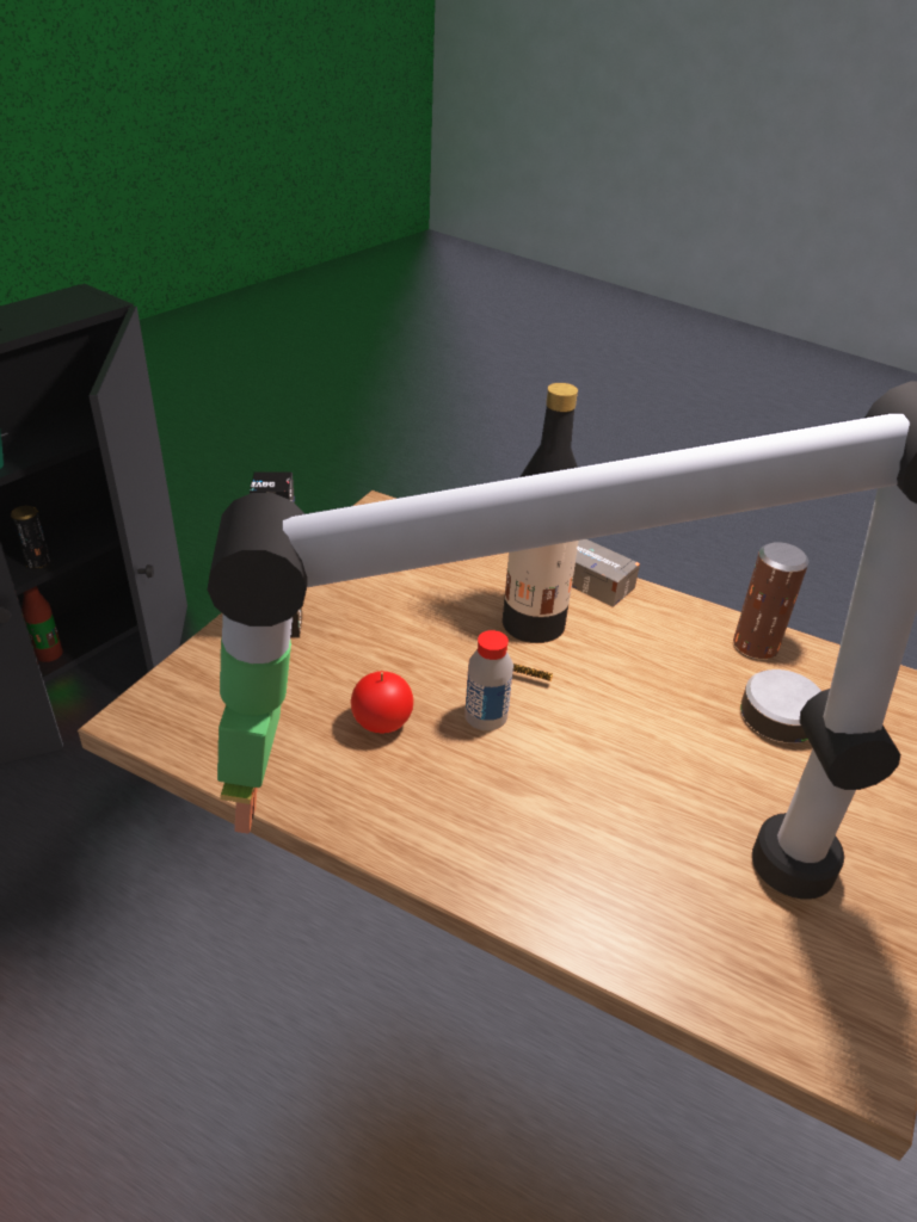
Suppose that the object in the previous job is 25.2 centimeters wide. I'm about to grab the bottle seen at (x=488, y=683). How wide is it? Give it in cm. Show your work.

Depth: about 94.3 cm
Opposite edges: (467, 678), (511, 682)
Apparent span = sqrt((511 - 467)^2 + (682 - 678)^2) = 44 px
Focal length: about 940 px
Actual span = depth * apparent span / focal length = 94.3 * 44 / 940 = 4.4 cm
